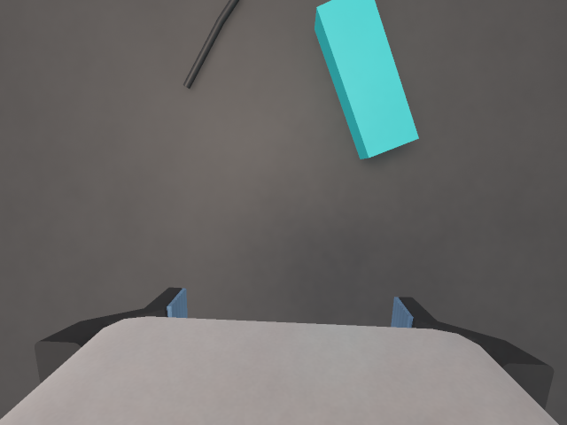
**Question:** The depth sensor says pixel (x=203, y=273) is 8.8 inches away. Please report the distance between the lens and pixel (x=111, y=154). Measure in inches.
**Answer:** The camera is separated from pixel (x=111, y=154) by 8.4 inches.

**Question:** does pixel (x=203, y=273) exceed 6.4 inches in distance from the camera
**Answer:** yes

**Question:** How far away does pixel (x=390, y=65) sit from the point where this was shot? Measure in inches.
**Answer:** Pixel (x=390, y=65) sits 6.6 inches from the camera.

